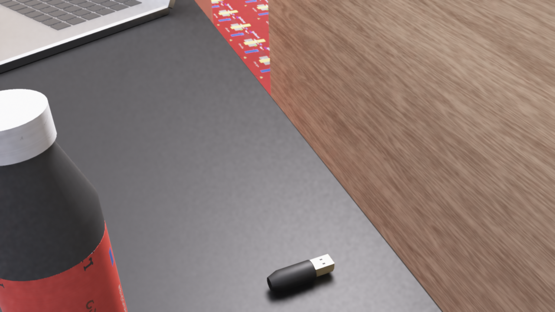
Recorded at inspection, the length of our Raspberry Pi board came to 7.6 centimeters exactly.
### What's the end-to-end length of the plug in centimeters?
Approximately 3.9 centimeters

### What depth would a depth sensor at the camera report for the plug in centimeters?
Approximately 31 centimeters

